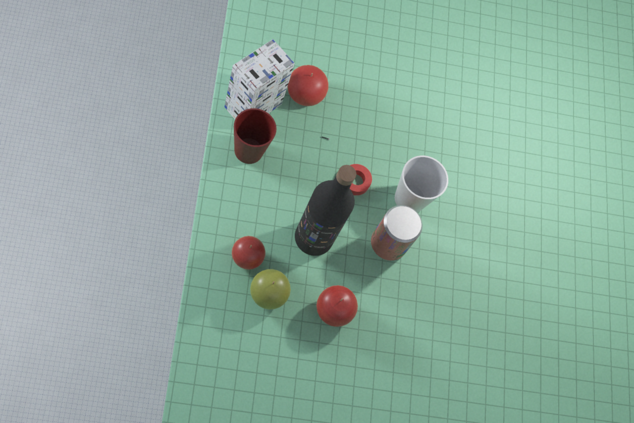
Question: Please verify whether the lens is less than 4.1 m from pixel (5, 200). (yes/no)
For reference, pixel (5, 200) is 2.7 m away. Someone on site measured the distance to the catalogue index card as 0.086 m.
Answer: yes

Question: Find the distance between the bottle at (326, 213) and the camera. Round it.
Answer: That's 1.6 m.

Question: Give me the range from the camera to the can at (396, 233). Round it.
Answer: It's 1.7 m away.

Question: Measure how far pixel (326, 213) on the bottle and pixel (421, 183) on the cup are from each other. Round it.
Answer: It comes to 0.3 m.

